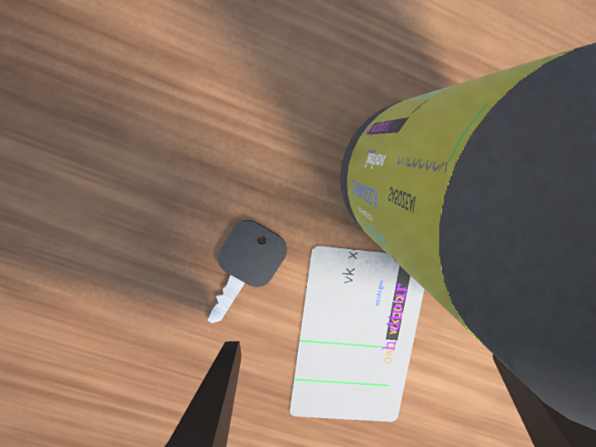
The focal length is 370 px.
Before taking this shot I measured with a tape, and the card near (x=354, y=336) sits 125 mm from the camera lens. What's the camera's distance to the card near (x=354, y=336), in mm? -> 125
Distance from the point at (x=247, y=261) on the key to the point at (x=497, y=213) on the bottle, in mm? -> 88
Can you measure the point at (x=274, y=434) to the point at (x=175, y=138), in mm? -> 105
